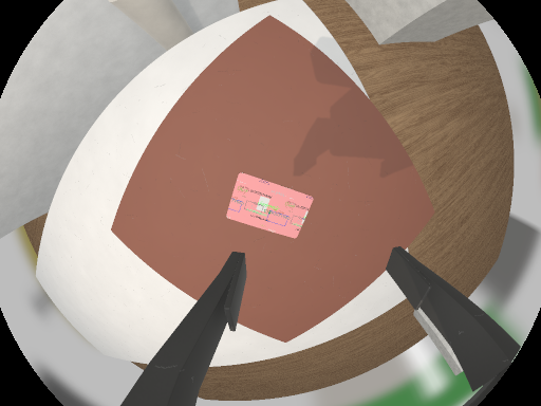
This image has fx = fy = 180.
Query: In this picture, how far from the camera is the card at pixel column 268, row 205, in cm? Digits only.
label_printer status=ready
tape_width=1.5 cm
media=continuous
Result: 19.7
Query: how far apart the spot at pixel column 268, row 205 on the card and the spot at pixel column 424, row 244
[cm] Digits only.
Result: 177.9
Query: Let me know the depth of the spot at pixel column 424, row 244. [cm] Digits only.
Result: 120.3
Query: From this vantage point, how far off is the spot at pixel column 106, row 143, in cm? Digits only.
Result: 16.5
